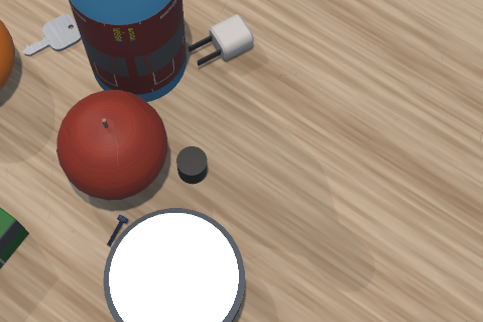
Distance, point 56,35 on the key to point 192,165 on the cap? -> 14.5 centimetres
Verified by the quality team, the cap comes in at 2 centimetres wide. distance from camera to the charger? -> 54.2 centimetres
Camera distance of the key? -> 56.2 centimetres
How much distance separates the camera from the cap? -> 50.4 centimetres
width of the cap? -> 2 centimetres
